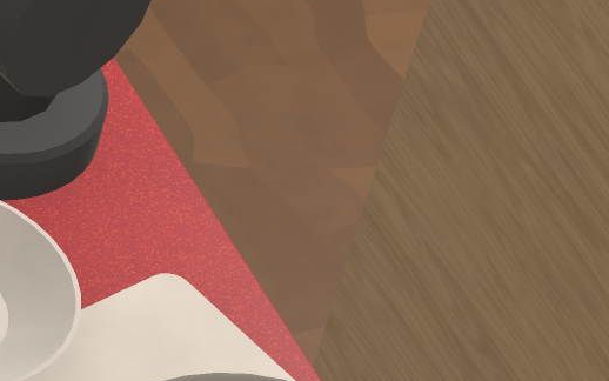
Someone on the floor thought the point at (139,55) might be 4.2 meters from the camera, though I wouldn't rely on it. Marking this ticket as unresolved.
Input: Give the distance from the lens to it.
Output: Roughly 3.89 meters from the viewpoint.
